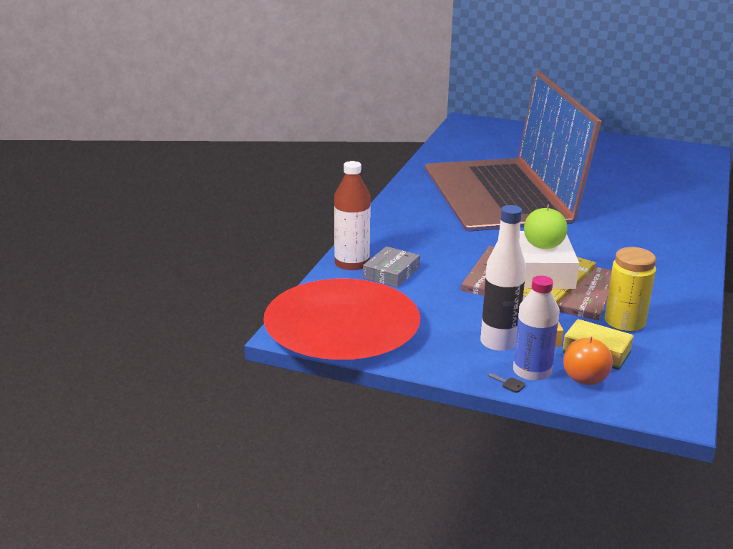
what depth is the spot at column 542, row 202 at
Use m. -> 1.93 m
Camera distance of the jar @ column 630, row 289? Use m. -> 1.47 m
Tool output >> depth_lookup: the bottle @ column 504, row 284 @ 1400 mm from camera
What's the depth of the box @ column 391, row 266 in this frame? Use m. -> 1.64 m
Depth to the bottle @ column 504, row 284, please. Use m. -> 1.4 m
